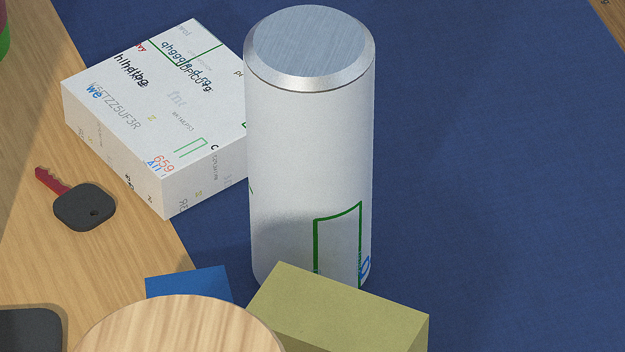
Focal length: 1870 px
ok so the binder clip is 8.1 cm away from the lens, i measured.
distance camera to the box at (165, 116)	87.1 cm.
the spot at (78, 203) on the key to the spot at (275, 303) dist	14.3 cm.
